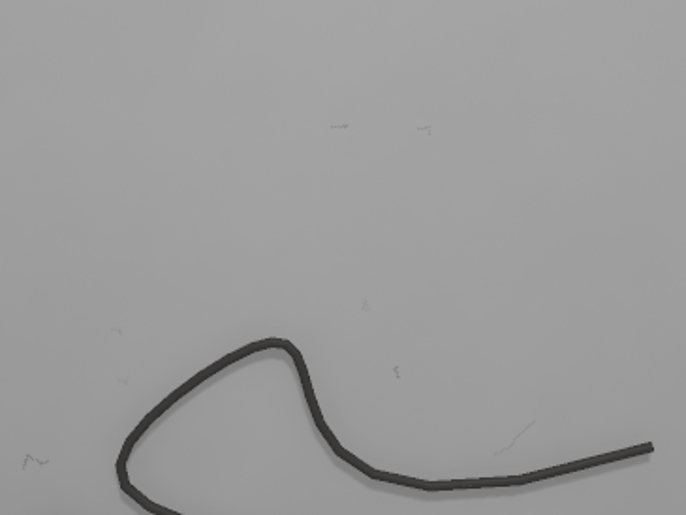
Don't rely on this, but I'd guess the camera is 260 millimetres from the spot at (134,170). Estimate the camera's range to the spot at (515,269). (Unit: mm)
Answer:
278
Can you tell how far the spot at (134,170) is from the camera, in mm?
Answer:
270
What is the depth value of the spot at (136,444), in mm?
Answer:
281
